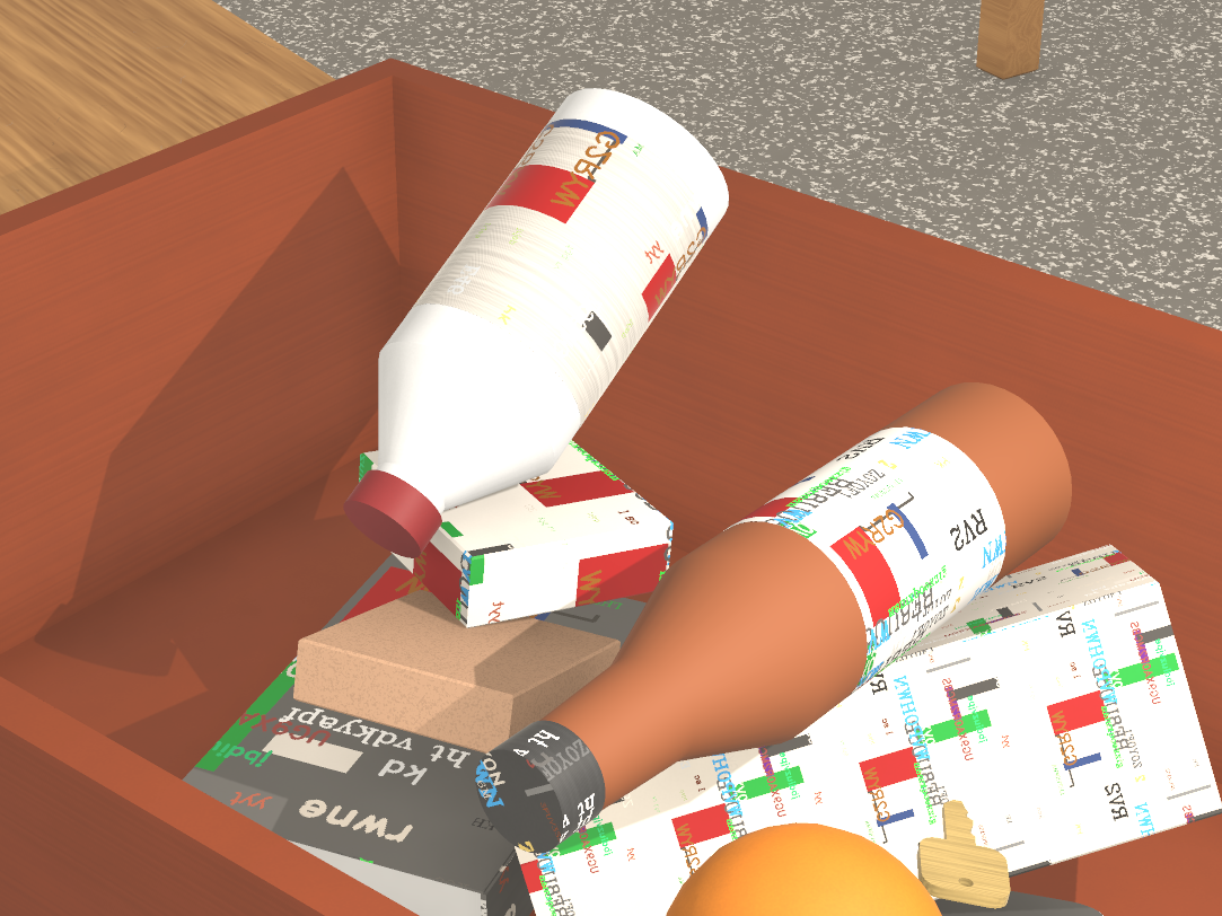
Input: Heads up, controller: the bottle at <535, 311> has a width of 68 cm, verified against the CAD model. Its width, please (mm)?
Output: I think there's been a mix-up: it looks like 68mm, not 68 cm.
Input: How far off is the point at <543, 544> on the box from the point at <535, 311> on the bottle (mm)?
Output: It comes to 76mm.
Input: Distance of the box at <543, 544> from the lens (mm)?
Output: Estimated at 840mm.
